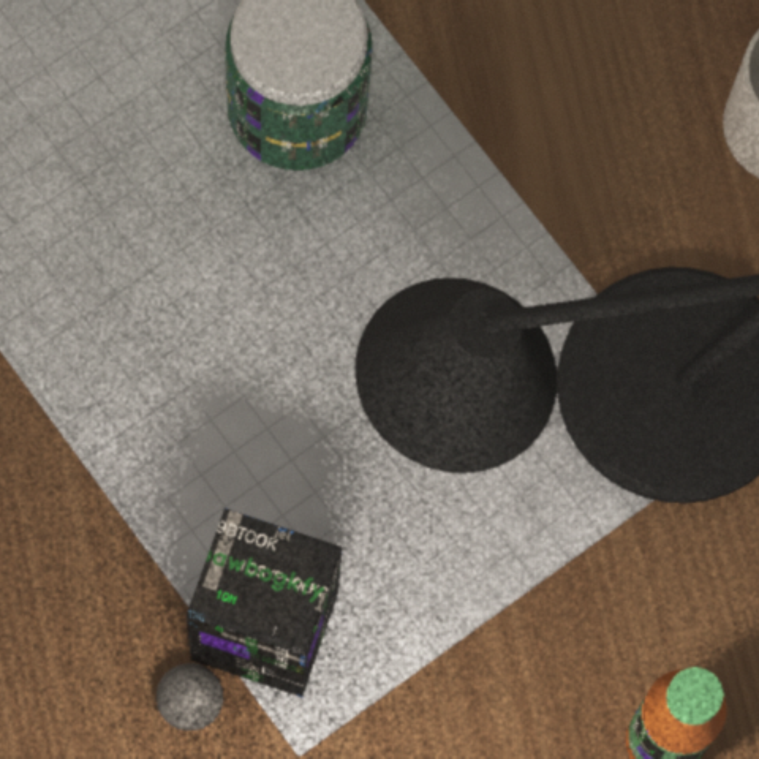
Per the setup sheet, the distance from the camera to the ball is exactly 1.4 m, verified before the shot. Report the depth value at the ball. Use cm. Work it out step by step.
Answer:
Depth = 140.0 cm (from the question)
Answer: 140.0 cm
